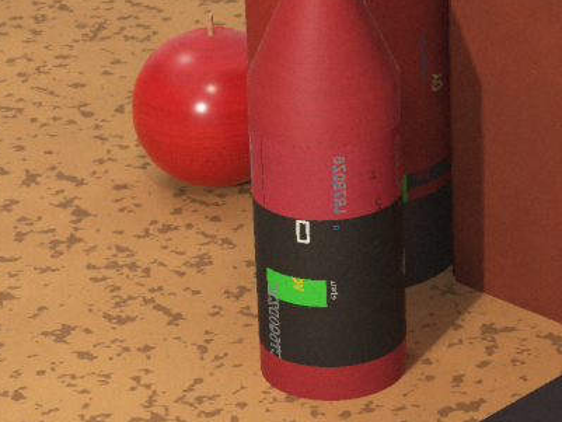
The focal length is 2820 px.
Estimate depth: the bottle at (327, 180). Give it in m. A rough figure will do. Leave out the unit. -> 1.07
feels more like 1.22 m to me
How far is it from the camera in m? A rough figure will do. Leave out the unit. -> 1.07
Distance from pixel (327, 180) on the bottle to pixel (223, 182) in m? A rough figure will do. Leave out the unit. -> 0.21
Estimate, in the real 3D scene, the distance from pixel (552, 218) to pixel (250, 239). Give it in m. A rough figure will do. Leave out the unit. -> 0.16
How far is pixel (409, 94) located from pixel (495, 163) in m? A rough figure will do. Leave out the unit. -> 0.04
